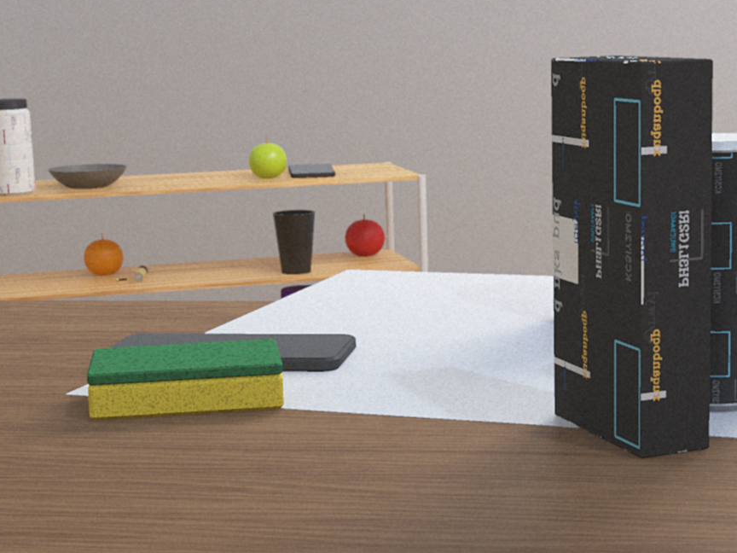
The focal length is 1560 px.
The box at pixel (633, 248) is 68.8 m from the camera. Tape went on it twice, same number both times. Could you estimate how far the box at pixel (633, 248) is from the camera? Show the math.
68.8 m can't be right, so I'll go by the picture.
Real size ~ 17.6 cm
Edges: (632, 56), (632, 452)
Size in pixels = 452 - 56 = 396 px
Depth = focal length * real size / size in pixels = 1560 * 17.6 / 396 = 69.3 cm
